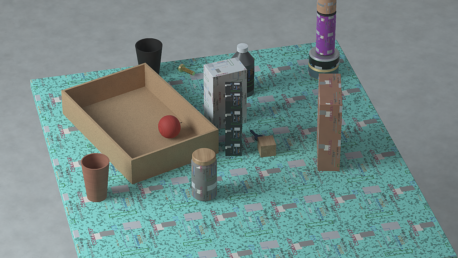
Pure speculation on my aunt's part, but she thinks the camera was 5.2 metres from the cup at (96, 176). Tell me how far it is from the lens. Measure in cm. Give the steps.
True span ≈ 12.3 cm
Edge pixels: (95, 153), (95, 201)
Apparent span = 201 - 153 = 48 px
Focal length ≈ 1770 px
Depth = focal length × true span / apparent span = 1770 × 12.3 / 48 = 453.6 cm
